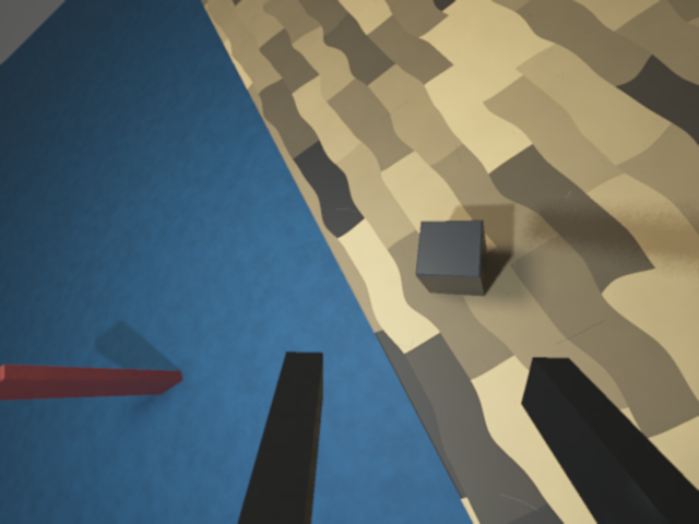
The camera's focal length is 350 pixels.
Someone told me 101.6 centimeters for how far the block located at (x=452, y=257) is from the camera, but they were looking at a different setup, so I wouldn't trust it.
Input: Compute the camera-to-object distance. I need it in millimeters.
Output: 286
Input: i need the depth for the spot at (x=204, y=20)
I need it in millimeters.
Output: 2036
